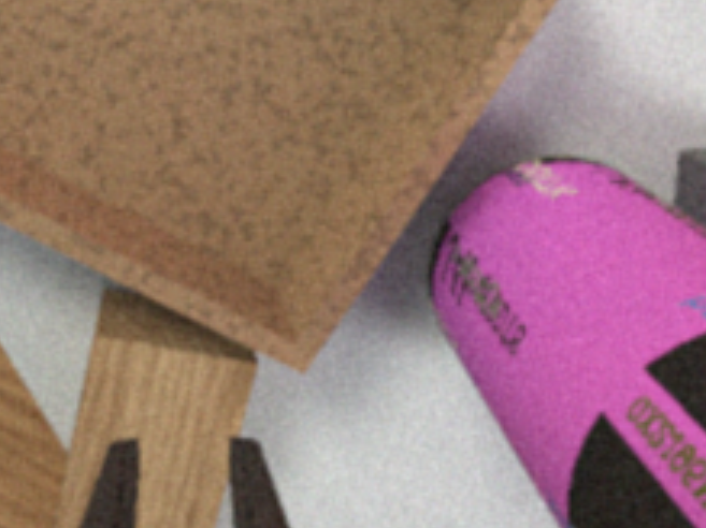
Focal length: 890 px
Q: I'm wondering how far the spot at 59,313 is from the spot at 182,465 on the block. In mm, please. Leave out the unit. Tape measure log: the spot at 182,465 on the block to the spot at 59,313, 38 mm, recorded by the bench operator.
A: 38
